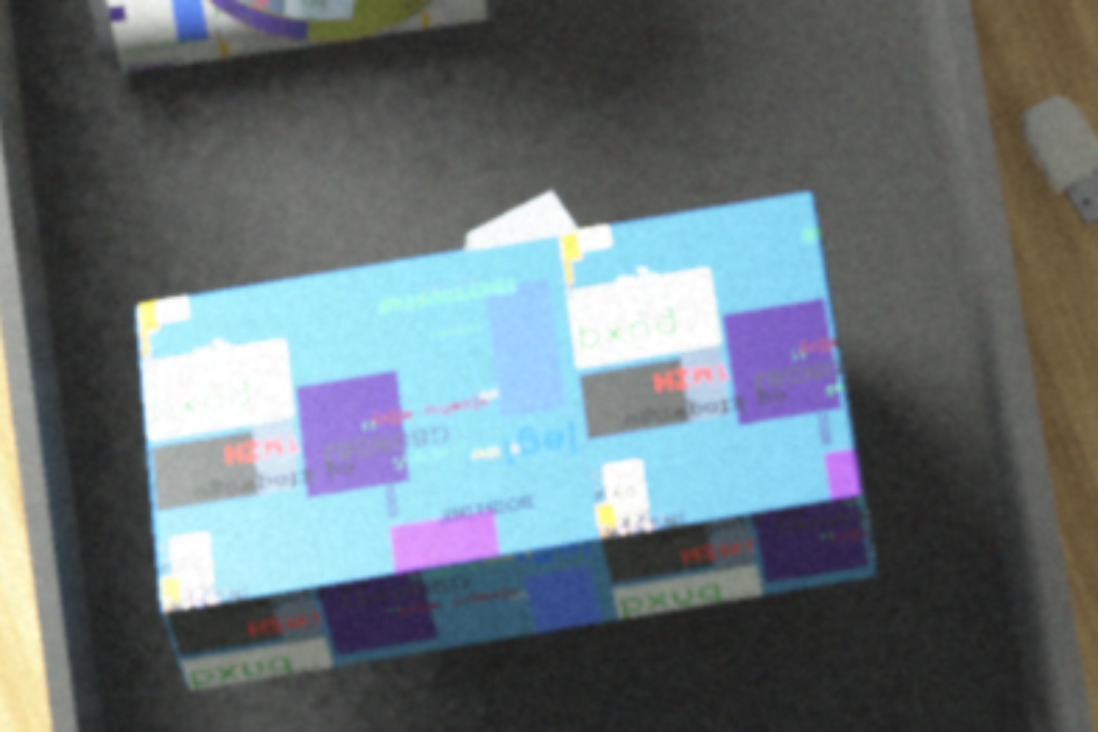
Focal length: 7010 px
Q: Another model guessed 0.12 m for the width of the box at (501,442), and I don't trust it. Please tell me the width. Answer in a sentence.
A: The true width of the box at (501,442) is 0.1 m.
